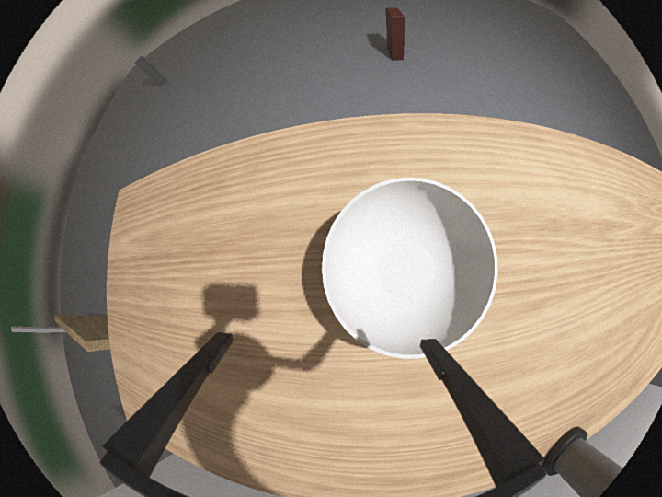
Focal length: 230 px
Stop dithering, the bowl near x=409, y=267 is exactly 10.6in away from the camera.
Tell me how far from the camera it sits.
10.6in
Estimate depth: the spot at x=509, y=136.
10.7in
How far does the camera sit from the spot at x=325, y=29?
62.9in
